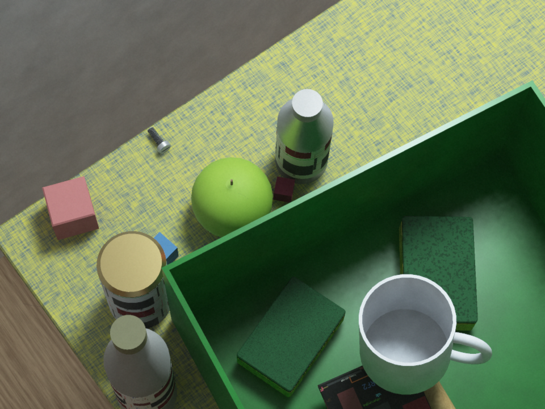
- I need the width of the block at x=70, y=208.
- 0.04 m
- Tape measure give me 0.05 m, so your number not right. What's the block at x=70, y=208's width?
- 0.05 m
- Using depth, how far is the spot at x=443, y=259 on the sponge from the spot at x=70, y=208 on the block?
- 0.43 m
